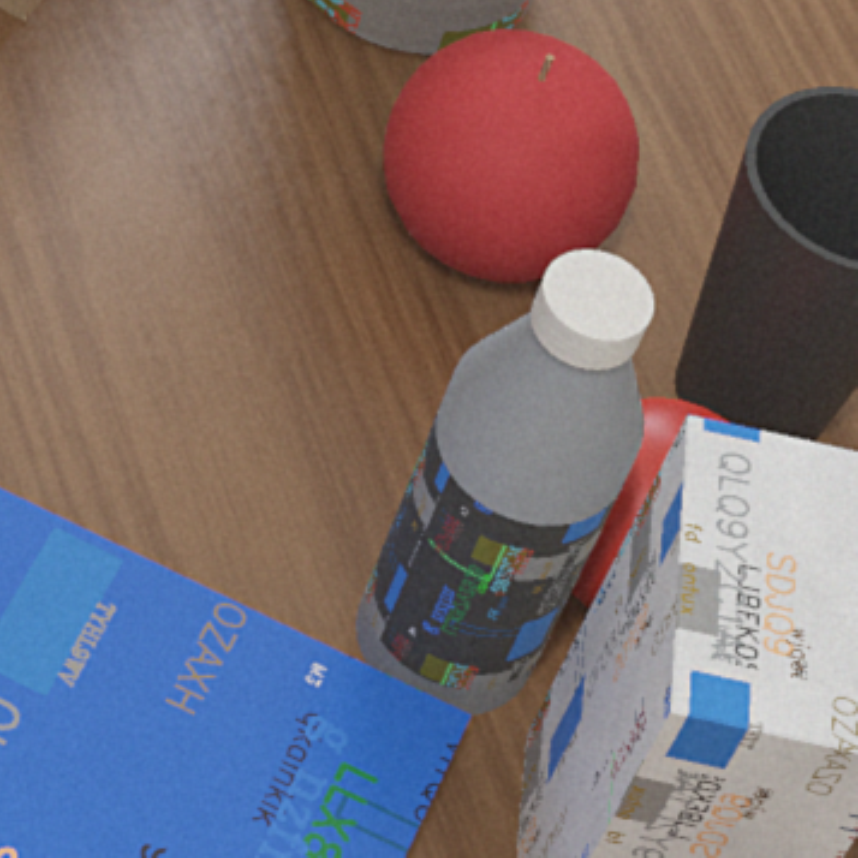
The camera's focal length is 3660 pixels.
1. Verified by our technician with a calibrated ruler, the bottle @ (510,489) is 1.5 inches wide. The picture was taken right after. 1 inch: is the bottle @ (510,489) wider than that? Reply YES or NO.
YES.
